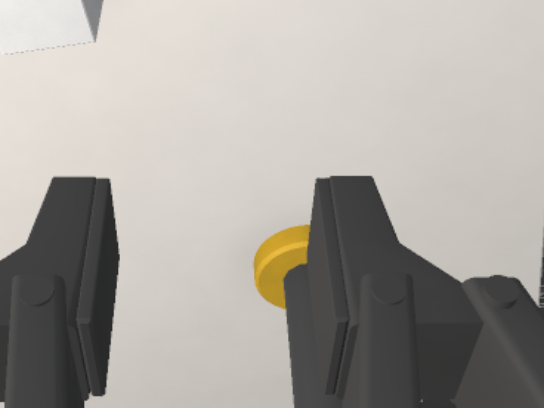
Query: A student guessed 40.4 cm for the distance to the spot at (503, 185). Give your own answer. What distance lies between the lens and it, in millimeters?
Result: approximately 635 mm
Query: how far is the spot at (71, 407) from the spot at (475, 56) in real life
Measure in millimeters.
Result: approximately 486 mm
